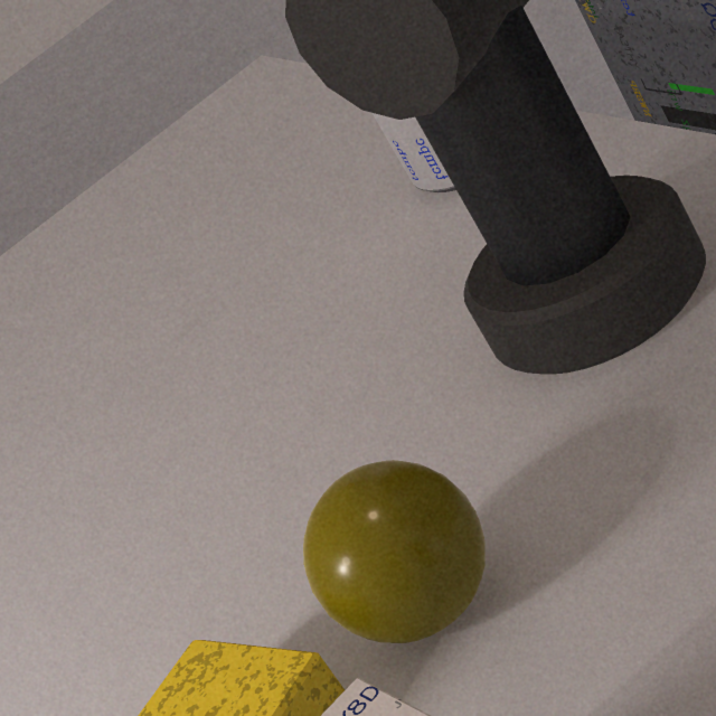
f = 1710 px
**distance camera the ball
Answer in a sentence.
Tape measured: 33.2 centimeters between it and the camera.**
The answer is 33.2 centimeters.

